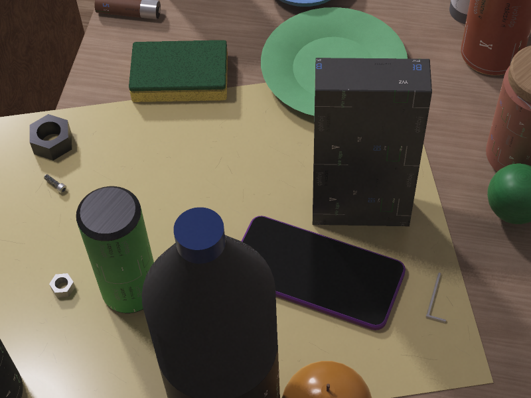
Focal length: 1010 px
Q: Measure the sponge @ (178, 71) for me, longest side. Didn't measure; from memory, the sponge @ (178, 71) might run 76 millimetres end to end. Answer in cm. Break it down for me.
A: Distance ≈ 104.6 cm
Opposite edges: (130, 72), (227, 70)
Apparent size = √((227 − 130)² + (72 − 70)²) = 97 px
Real size = distance × apparent size ÷ focal length = 104.6 × 97 ÷ 1010 = 10.0 cm
